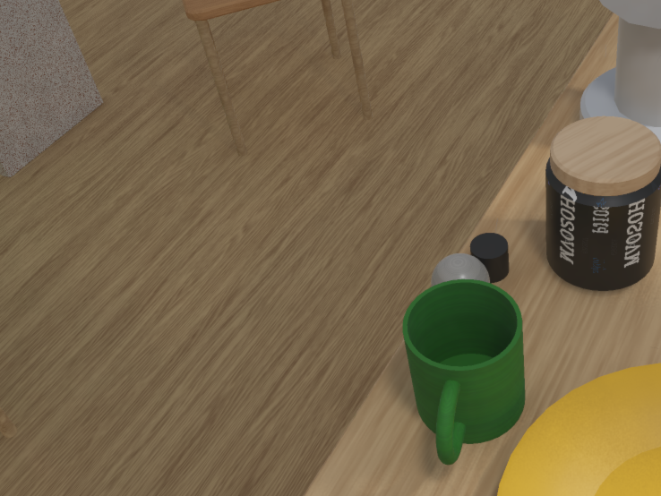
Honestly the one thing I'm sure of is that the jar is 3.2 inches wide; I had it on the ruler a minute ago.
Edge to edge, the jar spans 3.2 inches.
